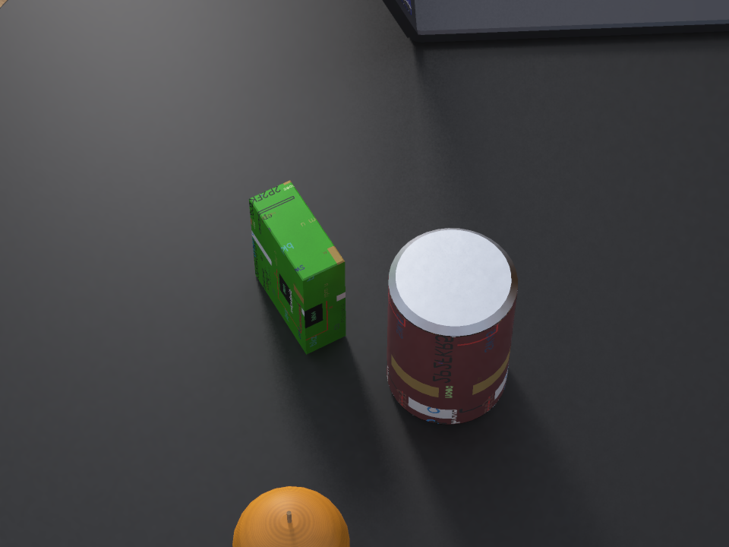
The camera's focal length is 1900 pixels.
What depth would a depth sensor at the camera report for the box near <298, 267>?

About 43.8 in.

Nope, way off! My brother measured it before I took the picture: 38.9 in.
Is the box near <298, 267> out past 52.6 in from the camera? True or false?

False

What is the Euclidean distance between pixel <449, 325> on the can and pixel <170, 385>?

Straight line: 7 in.

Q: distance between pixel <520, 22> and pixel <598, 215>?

5.7 in

